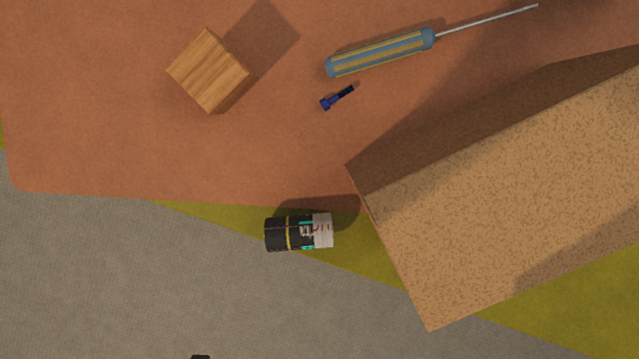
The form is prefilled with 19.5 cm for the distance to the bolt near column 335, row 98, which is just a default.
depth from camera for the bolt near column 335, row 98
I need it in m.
0.221
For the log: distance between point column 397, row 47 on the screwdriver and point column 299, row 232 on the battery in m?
0.144
